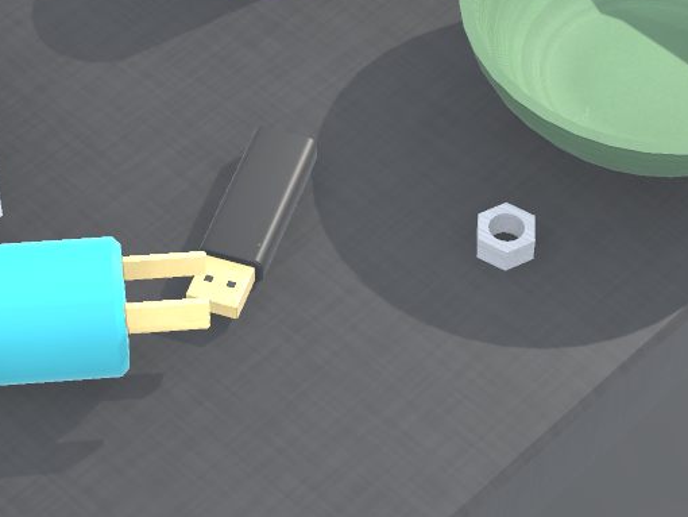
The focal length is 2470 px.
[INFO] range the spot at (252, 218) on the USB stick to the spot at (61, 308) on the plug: 61 mm
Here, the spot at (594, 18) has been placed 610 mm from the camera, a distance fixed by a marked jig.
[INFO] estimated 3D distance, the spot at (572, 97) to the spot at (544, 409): 90 mm
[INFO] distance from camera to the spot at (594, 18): 610 mm
